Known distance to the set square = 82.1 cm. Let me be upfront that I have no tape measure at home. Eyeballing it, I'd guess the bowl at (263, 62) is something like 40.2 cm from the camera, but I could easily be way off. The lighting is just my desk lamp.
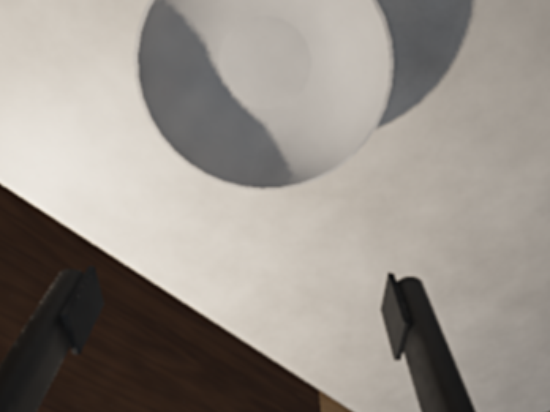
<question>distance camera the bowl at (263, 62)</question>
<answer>Approx. 36.4 cm.</answer>
